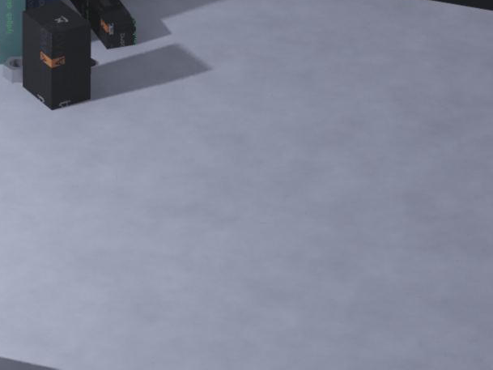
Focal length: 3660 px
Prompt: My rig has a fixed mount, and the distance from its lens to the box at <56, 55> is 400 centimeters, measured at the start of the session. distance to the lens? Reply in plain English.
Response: The camera sees the box at <56, 55> at a depth of 400 centimeters.

